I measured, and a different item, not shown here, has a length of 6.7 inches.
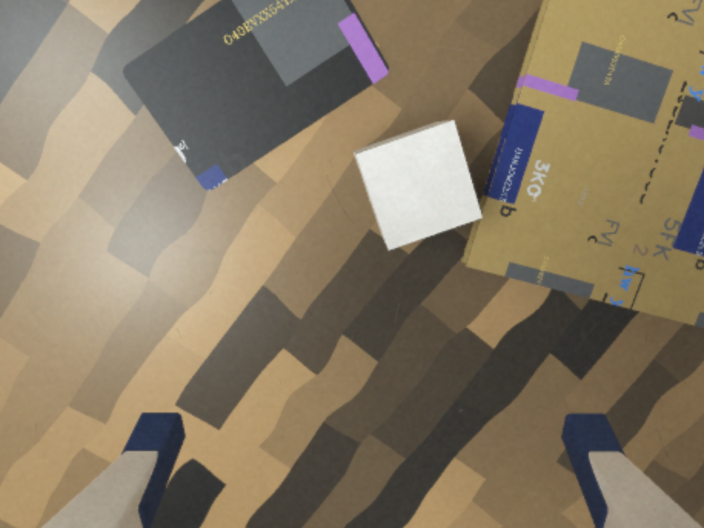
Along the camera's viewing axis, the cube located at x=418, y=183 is 8 inches out.
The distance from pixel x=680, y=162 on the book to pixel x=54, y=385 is 11 inches.
